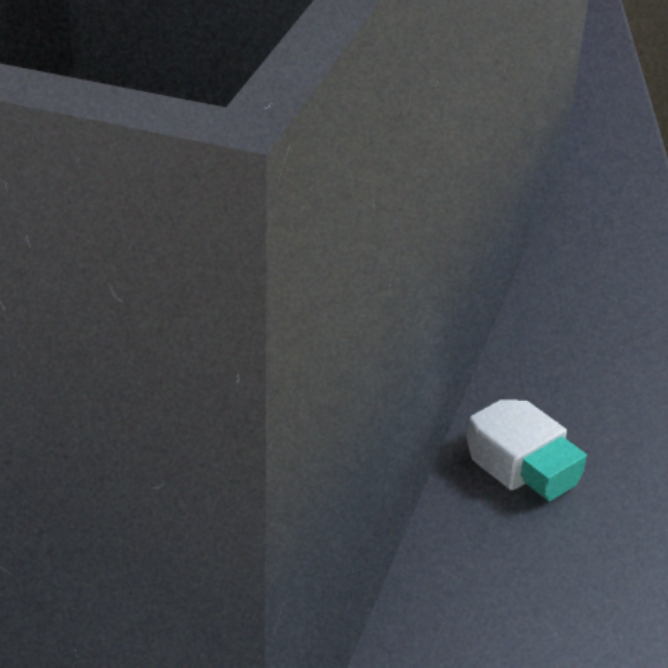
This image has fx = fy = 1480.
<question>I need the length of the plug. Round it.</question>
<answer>roughly 3 centimeters</answer>
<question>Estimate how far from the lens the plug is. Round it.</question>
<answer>roughly 39 centimeters</answer>
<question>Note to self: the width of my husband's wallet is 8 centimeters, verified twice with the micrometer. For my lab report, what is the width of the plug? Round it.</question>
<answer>roughly 2 centimeters</answer>
